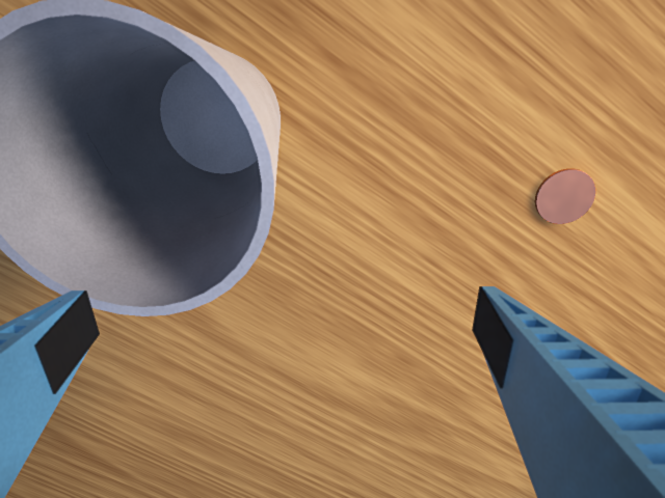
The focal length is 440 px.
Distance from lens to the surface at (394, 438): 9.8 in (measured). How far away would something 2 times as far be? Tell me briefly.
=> That comes to 19.6 in.
